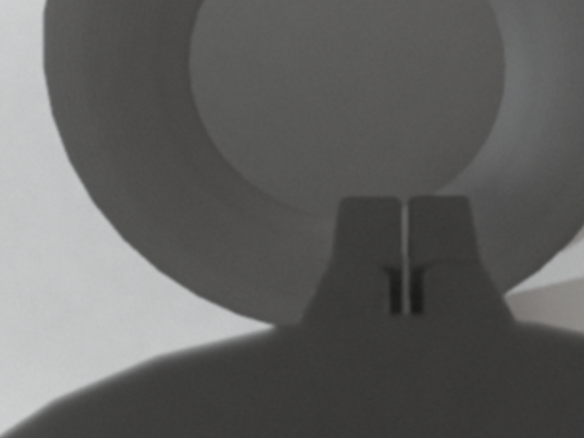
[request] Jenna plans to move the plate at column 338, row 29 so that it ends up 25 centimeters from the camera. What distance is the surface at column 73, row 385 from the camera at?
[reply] Roughly 25 centimeters from the viewpoint.
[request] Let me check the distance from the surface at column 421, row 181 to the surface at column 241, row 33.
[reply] That's roughly 6 centimeters.
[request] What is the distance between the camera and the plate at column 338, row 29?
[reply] Its depth is about 18 centimeters.
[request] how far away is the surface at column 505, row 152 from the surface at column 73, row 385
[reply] About 16 centimeters apart.
